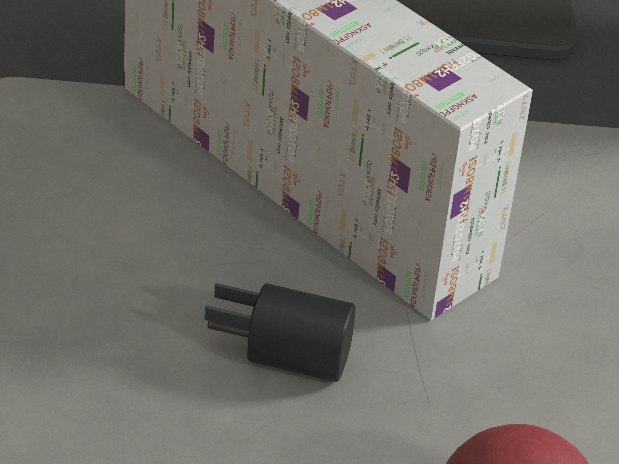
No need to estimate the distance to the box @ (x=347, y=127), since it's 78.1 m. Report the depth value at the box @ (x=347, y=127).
I think there's been a mix-up: it looks like 78.1 cm, not 78.1 m.

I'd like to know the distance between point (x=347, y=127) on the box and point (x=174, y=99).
11.1 cm

